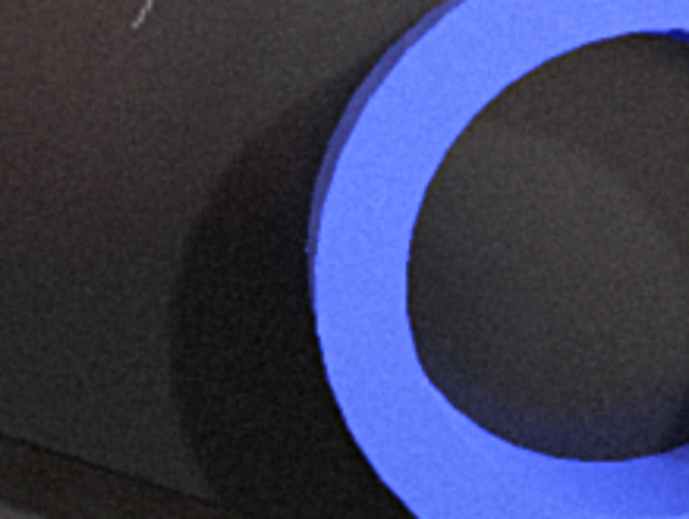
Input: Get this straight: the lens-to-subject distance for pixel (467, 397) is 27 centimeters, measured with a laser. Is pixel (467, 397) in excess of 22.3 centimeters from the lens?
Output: Yep
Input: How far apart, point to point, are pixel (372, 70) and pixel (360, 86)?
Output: 0.4 centimeters
